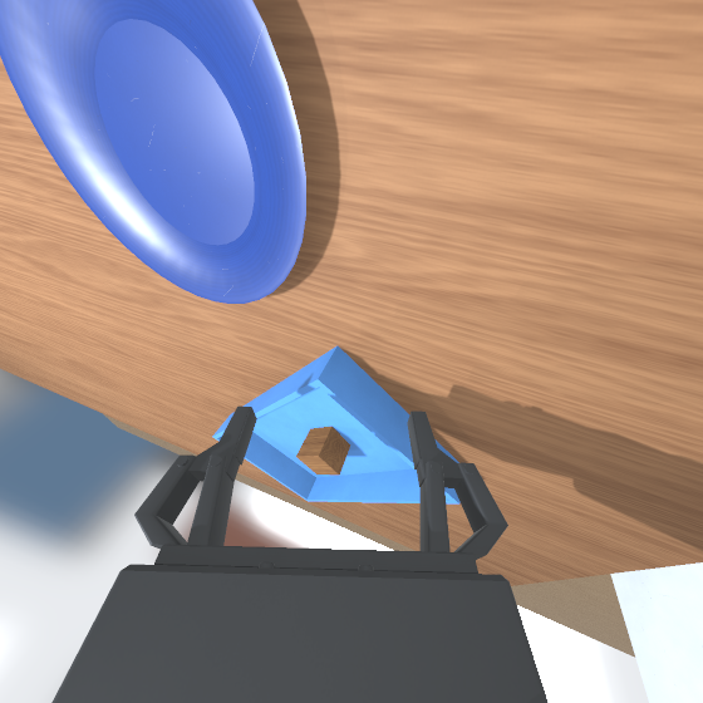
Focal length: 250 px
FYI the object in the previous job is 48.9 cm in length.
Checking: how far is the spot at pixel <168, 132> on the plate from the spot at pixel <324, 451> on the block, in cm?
Somewhere around 22.6 cm.
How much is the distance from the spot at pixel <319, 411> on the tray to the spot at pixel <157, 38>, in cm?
Estimated: 22.3 cm.
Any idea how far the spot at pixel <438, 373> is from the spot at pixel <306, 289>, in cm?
Roughly 9.6 cm.
